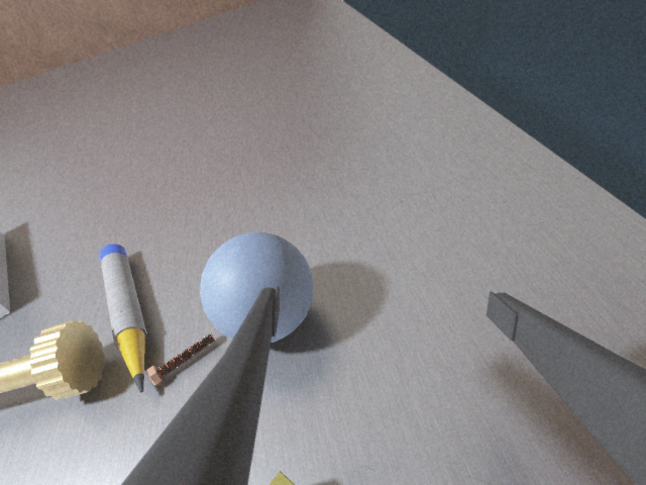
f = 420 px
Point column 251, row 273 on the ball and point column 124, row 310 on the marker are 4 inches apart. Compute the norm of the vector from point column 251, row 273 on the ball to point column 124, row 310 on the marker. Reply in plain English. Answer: It comes to 4 inches.
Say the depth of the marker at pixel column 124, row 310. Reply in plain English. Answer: Depth: 9 inches.
